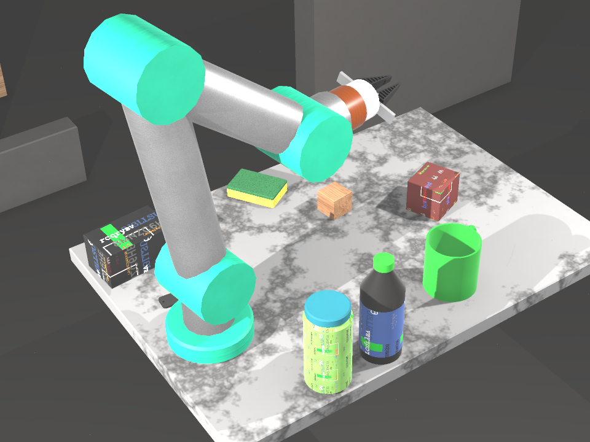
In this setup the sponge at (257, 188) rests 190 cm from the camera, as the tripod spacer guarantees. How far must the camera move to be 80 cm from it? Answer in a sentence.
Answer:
Going by the figure you gave, it's 110 cm.
